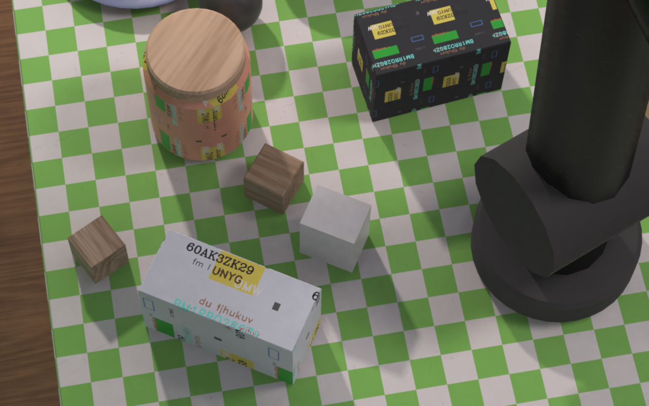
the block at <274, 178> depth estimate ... 1.46m
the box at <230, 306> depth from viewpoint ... 1.37m
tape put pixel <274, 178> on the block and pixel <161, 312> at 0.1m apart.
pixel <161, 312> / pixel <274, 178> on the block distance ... 0.1m
